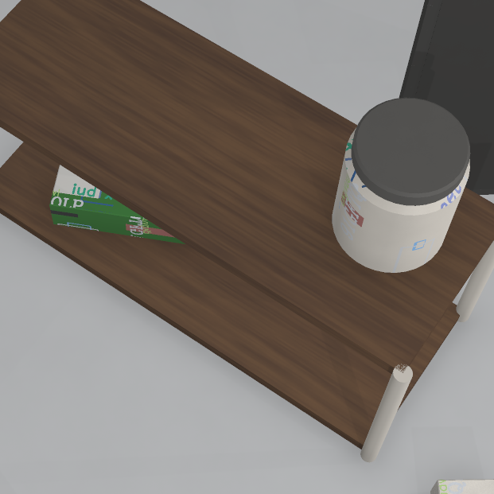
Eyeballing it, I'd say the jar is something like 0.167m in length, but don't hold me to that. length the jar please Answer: It's 0.13m long.
